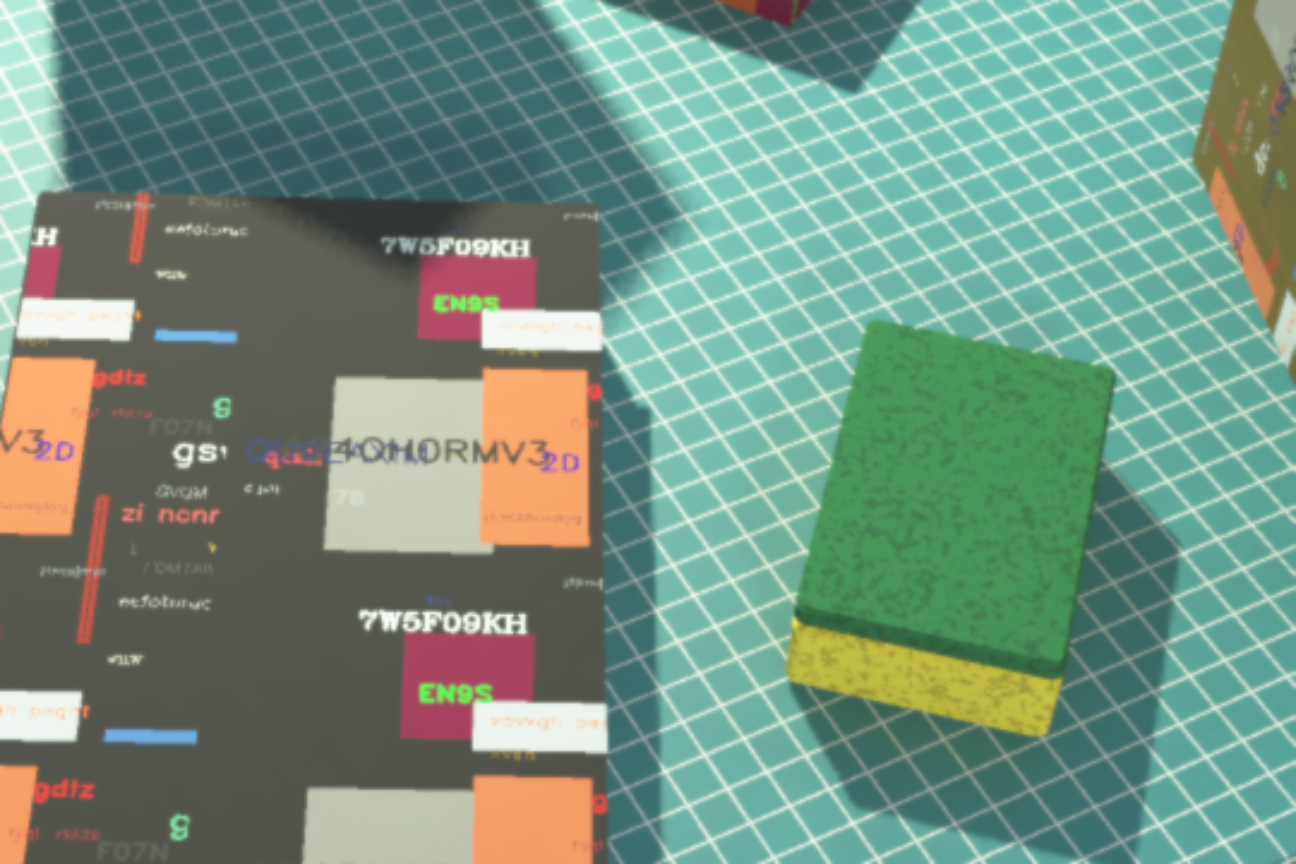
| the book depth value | 602 mm. |
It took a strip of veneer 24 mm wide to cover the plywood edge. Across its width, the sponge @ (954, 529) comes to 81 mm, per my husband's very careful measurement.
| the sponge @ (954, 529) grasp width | 81 mm. |
